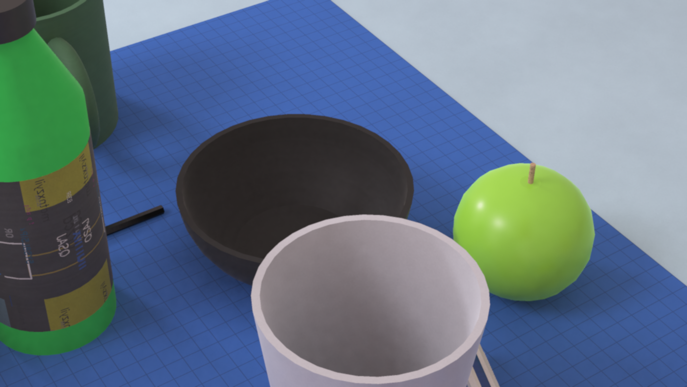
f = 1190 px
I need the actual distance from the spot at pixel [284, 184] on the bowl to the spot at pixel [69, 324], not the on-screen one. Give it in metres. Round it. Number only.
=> 0.14
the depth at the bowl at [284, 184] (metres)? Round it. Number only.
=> 0.6
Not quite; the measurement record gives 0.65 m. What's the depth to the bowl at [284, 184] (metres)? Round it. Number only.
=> 0.65
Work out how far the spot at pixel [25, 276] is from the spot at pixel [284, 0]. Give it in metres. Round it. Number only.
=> 0.35
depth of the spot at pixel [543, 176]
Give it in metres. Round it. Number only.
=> 0.58
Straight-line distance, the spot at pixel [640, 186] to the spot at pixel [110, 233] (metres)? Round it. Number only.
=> 0.3
